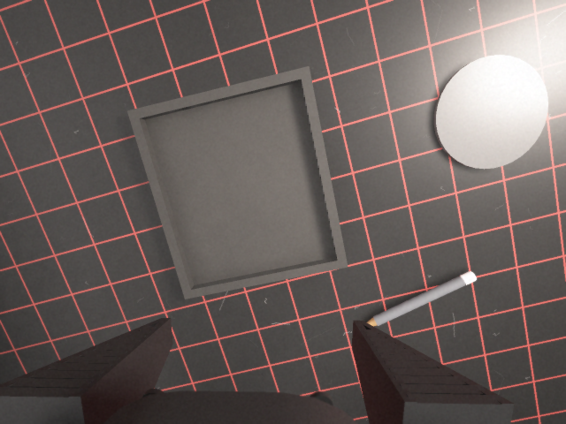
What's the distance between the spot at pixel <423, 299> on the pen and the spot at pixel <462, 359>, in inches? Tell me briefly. About 3.1 inches, straight-line.
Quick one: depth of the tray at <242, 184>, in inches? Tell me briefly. Roughly 10.2 inches from the viewpoint.
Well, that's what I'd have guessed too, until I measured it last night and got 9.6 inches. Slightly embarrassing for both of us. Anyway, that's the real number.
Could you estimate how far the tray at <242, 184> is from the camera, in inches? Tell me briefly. Using the given value, 9.6 inches.
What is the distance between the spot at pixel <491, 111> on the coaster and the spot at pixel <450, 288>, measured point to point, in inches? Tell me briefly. It comes to 5.5 inches.
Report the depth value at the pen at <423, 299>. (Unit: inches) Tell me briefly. 10 inches.
